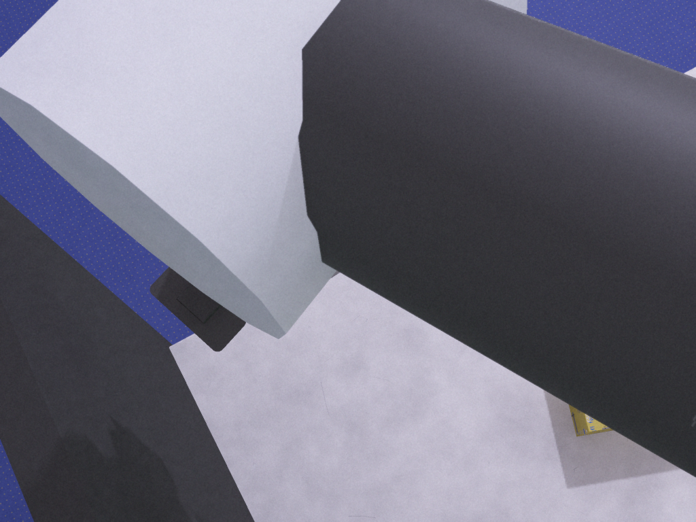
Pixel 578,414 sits 67.8 cm from the camera.
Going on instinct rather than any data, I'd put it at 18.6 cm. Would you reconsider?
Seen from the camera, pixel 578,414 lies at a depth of 67.8 cm.
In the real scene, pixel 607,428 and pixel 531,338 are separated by 55.1 cm, point to point.
